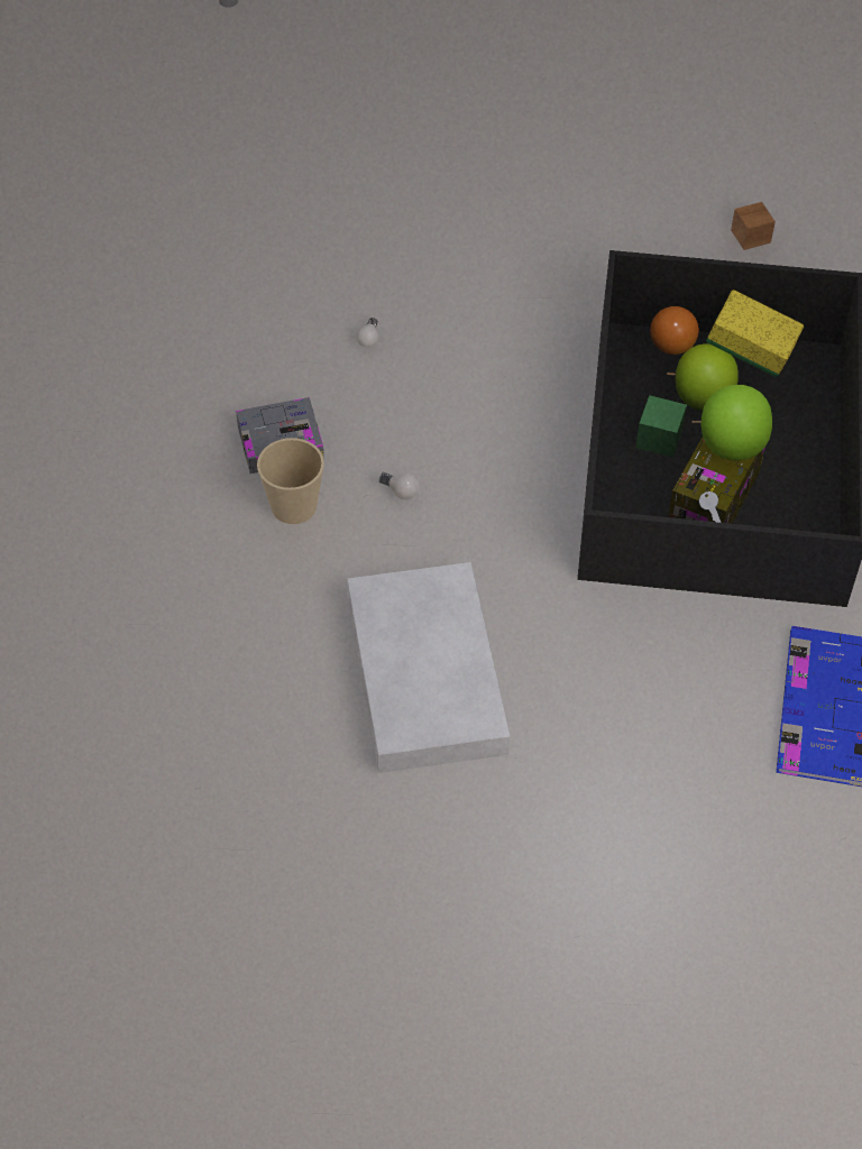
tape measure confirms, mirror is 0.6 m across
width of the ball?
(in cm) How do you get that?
Distance ~ 230.8 cm
Endpoints: (650, 330), (697, 330)
Size in pixels = 697 - 650 = 47 px
Focal length ~ 1970 px
True size = distance * size in pixels / focal length = 230.8 * 47 / 1970 = 5.5 cm
